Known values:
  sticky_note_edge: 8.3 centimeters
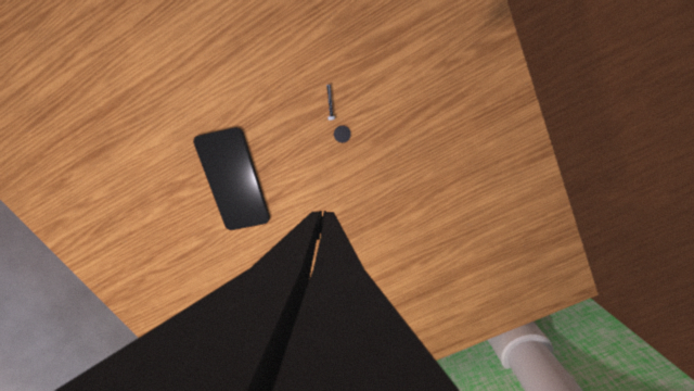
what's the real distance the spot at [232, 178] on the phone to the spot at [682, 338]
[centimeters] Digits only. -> 250.3
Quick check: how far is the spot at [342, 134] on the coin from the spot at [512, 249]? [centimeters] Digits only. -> 32.2
